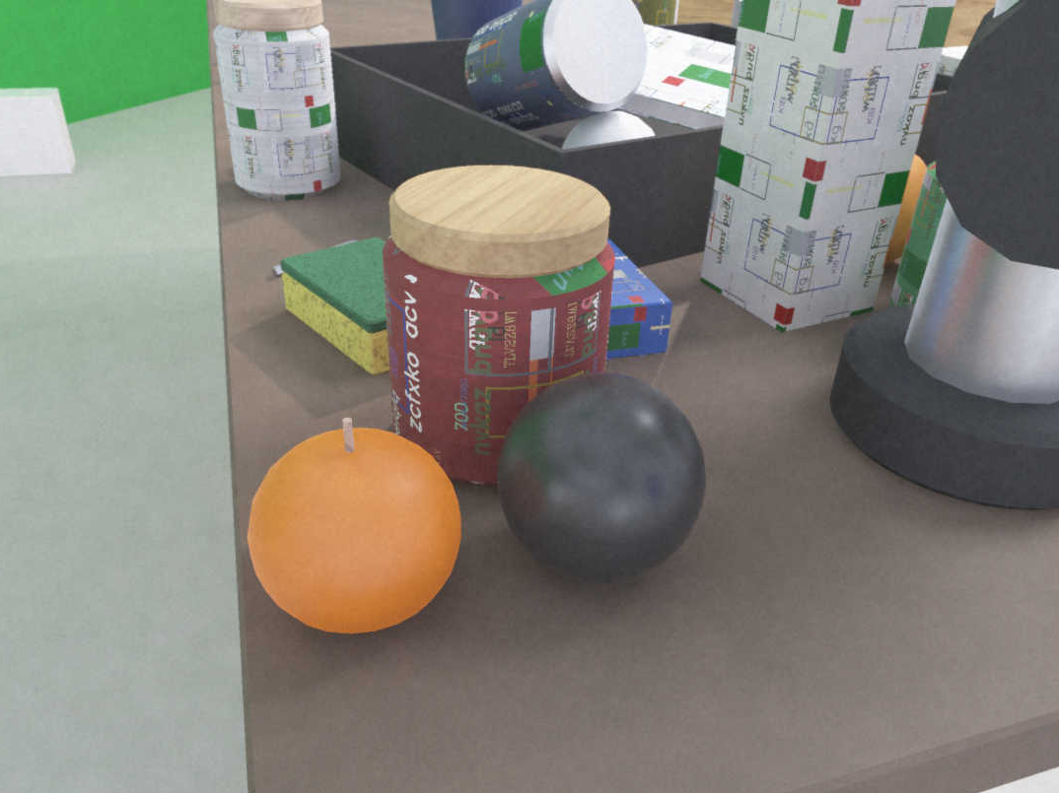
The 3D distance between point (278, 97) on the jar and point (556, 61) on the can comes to 178 millimetres.
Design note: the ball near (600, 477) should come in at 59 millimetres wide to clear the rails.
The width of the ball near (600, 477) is 63 millimetres.
